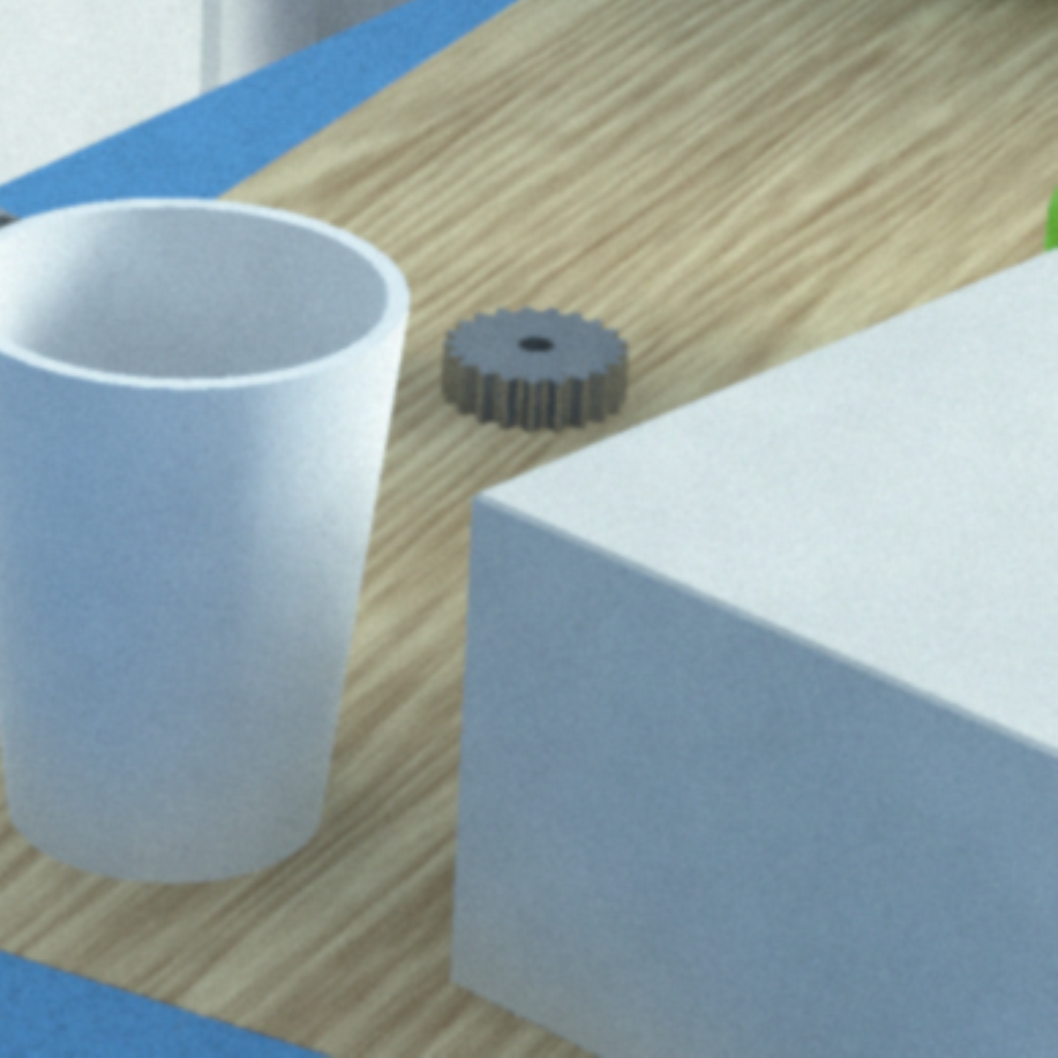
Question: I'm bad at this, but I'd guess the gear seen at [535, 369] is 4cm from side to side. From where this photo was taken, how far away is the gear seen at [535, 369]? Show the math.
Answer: Actual size ≈ 3.1 cm
Opposite edges: (443, 369), (625, 369)
Size in the image = 625 − 443 = 182 px
Focal length ≈ 6920 px
Depth = focal length × actual size ÷ size in the image = 6920 × 3.1 ÷ 182 = 117.9 cm
